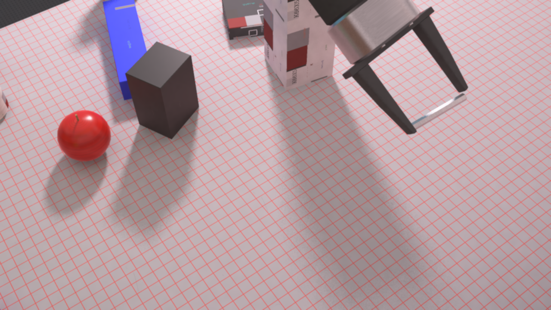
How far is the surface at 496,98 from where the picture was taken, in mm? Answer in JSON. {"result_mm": 867}
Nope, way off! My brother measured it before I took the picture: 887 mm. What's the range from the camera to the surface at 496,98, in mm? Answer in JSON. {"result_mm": 887}
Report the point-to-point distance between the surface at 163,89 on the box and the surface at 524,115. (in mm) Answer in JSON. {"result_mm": 499}
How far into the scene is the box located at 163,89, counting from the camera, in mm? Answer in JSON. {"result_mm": 770}
